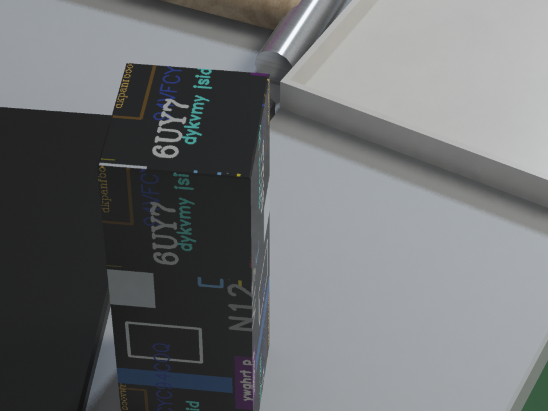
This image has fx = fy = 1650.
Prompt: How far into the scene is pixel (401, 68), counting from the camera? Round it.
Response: 1.06m.

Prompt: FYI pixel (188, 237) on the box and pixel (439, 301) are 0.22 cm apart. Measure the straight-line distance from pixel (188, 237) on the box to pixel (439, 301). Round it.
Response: It looks closer to 0.22m, so I'd double-check that 0.22 cm.

